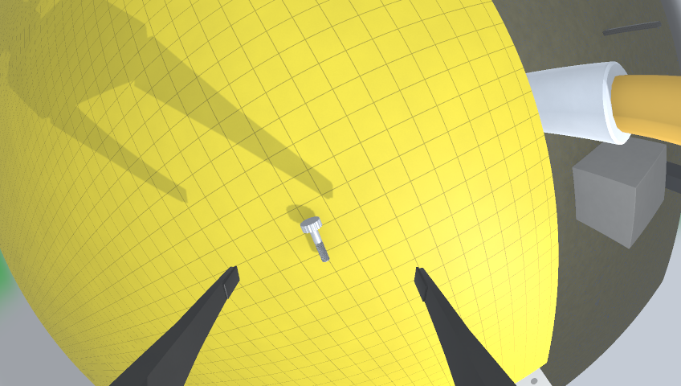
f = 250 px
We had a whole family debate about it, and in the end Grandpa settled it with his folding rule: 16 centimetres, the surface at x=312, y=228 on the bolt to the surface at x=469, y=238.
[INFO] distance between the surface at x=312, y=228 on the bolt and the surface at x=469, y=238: 16 centimetres
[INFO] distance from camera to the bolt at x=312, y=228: 21 centimetres
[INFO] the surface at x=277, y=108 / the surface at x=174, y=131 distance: 10.6 centimetres
